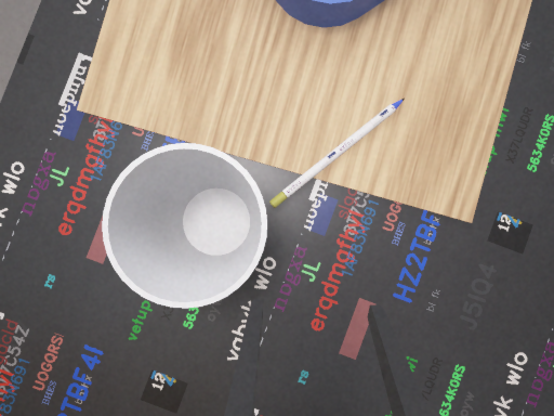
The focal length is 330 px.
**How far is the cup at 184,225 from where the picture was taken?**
272 mm

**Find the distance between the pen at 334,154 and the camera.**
269 mm

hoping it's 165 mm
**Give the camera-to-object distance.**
269 mm

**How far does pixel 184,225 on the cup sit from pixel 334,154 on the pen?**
135 mm

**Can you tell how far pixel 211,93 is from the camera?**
277 mm

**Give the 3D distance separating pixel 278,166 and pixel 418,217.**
124 mm

